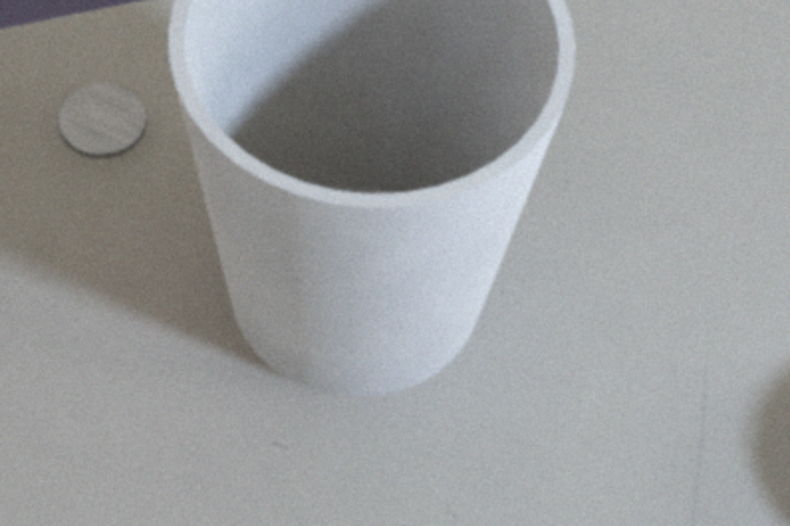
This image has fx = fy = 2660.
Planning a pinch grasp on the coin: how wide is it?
approx. 19 mm

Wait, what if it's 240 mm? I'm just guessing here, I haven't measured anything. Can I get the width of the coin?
approx. 19 mm

